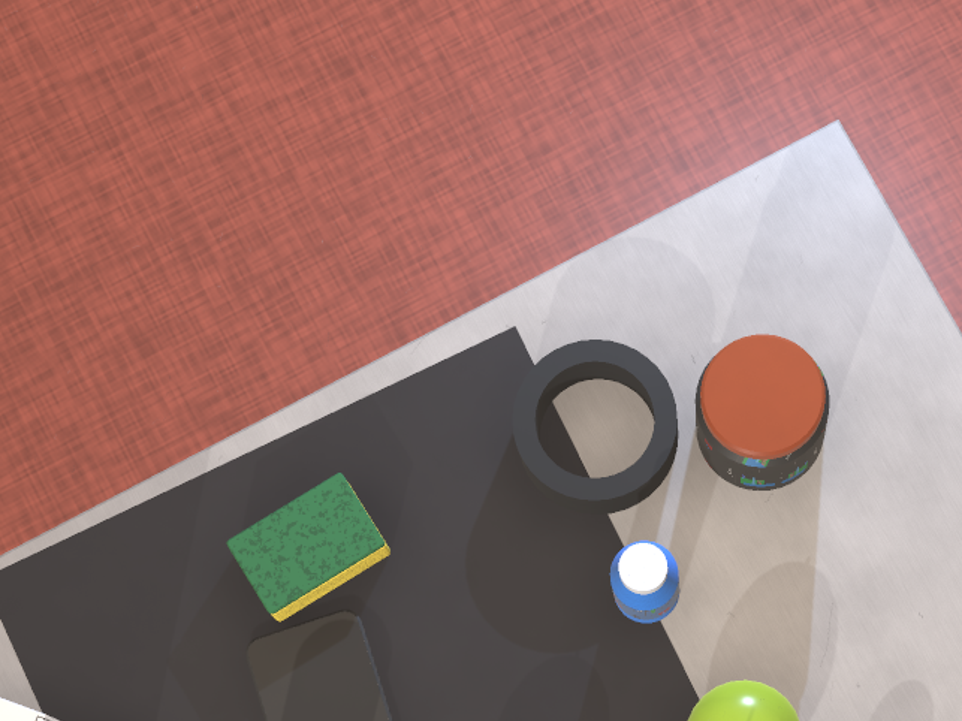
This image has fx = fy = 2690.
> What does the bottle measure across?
~0.04 m
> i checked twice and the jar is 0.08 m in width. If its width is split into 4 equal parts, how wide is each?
0.02 m
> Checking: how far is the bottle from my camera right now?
~1.62 m
